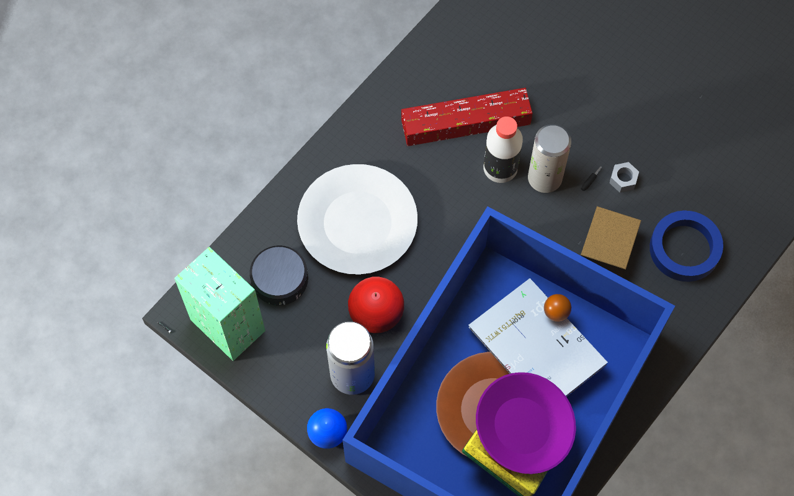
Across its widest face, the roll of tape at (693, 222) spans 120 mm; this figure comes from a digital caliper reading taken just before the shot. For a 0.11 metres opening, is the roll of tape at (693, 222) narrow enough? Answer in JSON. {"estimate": false}
